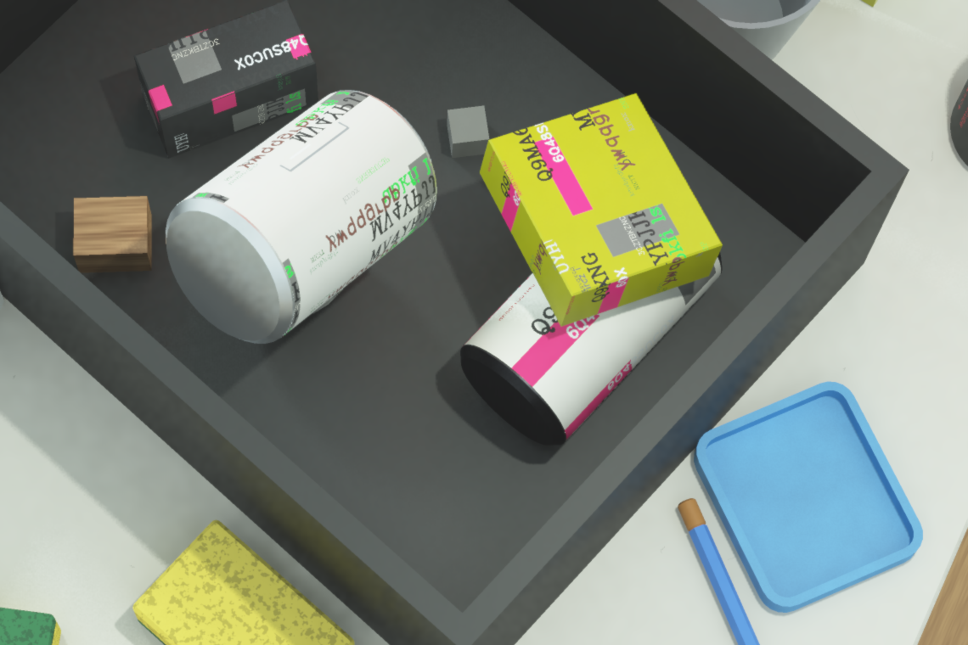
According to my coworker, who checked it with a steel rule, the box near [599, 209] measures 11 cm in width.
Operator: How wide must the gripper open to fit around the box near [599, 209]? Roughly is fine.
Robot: 11 cm
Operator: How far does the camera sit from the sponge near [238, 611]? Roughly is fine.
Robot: About 160 cm
